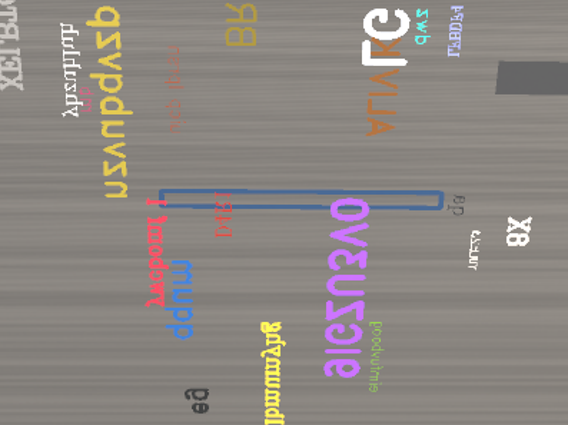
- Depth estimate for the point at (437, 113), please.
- It's 273 mm away.
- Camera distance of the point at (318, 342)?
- The point at (318, 342) sits about 300 mm away.
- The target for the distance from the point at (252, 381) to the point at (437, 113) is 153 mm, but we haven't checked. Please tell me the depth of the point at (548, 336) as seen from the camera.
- Looks like 300 mm.
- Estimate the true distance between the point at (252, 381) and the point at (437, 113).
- I'd say 63 mm.
